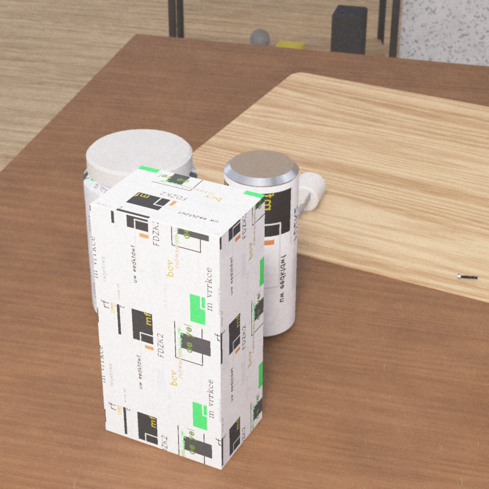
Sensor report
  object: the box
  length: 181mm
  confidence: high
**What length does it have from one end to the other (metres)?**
0.181

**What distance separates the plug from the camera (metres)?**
1.01

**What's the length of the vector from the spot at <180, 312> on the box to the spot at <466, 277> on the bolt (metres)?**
0.325

